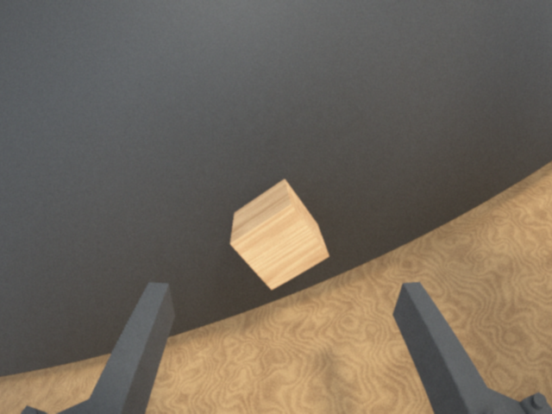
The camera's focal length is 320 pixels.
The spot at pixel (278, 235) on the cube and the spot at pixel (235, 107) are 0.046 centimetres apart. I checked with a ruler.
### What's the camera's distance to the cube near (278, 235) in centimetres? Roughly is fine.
Maybe 13 centimetres.

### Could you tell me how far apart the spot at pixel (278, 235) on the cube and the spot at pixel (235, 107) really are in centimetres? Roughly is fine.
About 6 centimetres, going by the photo. Is 0.046 centimetres a typo?

